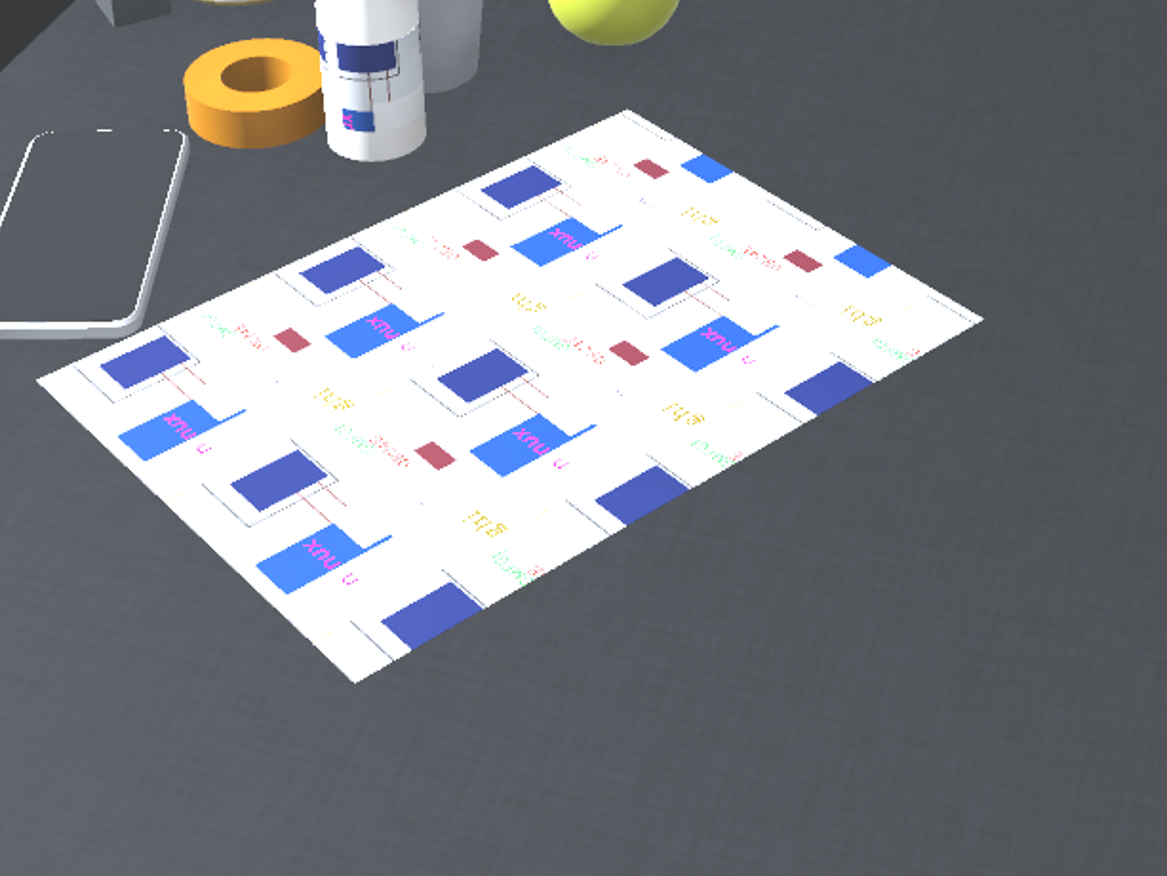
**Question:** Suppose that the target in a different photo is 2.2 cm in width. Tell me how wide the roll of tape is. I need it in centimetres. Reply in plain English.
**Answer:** Probably around 5.9 cm.

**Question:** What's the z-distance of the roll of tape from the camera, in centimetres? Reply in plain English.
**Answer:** Around 104.2 cm.

